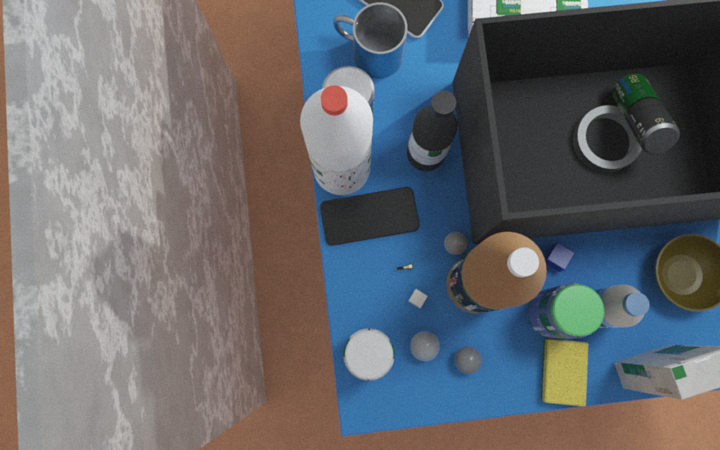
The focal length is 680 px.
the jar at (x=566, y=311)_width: 70 mm
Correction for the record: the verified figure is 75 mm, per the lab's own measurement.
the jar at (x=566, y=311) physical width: 75 mm
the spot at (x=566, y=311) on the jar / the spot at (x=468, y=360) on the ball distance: 173 mm
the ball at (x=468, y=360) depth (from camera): 1035 mm
